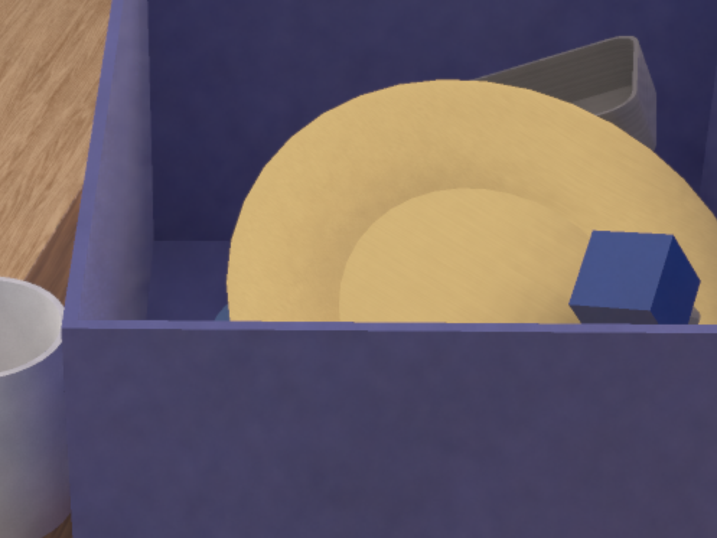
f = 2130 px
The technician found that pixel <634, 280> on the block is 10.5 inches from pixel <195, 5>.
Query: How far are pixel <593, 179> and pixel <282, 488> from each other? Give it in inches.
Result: 8.5 inches.
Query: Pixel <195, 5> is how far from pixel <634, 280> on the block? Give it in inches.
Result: 10.5 inches.
